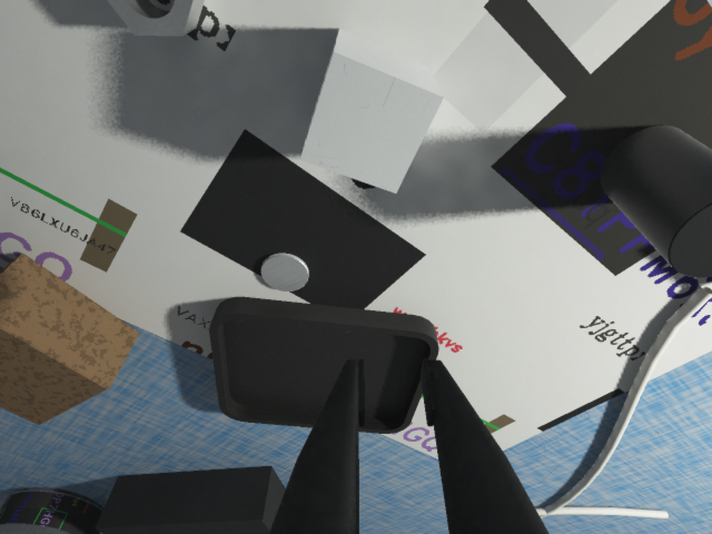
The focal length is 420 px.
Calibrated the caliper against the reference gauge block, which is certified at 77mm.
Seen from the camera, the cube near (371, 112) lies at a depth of 123mm.
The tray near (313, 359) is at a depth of 244mm.
